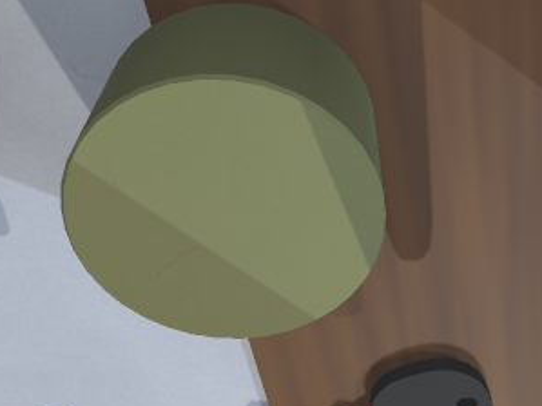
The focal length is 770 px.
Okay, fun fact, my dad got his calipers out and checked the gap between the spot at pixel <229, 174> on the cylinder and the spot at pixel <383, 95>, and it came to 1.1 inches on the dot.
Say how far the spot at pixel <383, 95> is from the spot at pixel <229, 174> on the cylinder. 1.1 inches
